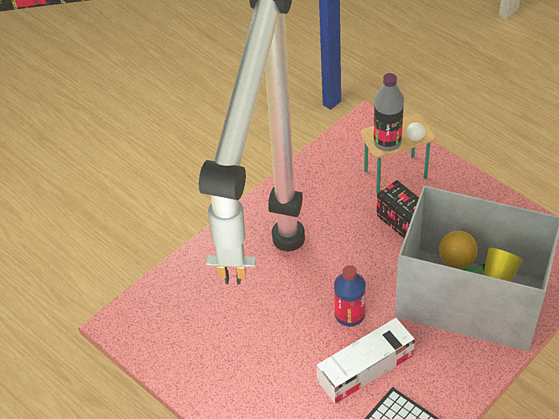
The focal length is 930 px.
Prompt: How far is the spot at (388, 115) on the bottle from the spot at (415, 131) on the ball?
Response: 0.1m.

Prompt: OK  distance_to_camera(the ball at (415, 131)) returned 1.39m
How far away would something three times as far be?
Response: 4.17m.

